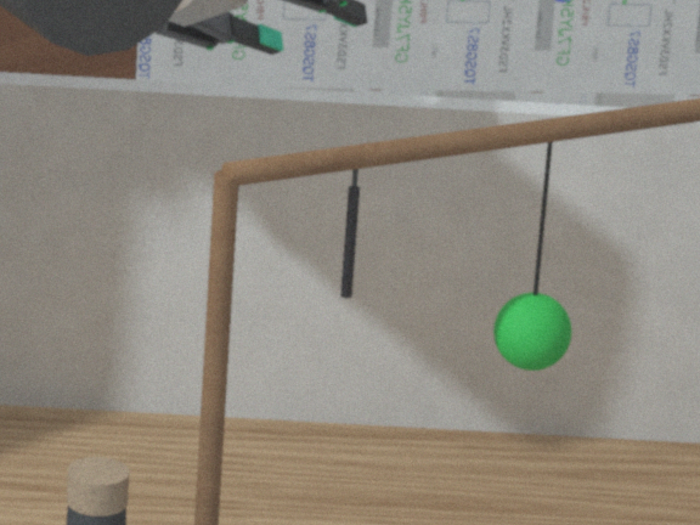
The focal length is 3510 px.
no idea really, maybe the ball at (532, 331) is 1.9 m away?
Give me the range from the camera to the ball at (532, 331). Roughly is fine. around 1.8 m
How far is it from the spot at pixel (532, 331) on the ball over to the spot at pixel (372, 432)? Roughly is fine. around 0.5 m
